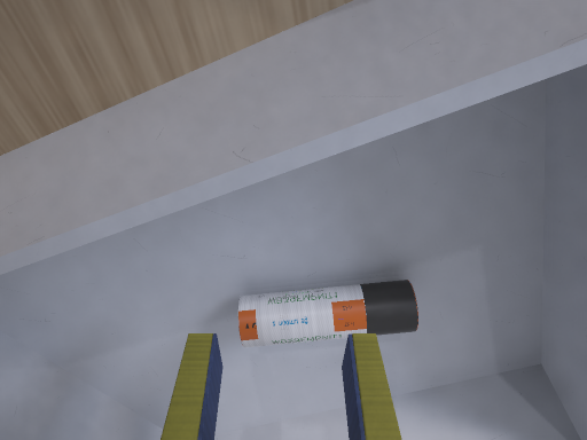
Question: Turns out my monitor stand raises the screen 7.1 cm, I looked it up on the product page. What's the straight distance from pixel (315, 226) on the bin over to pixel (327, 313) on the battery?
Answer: 3.5 cm

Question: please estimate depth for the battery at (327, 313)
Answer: 16.2 cm

